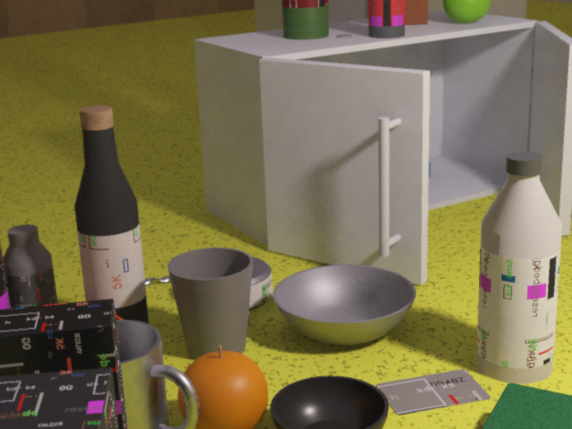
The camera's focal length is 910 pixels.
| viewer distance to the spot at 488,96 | 1.36 meters. |
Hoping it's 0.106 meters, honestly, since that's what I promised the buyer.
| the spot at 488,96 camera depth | 1.36 meters. |
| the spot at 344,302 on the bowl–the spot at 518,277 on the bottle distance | 0.231 meters. |
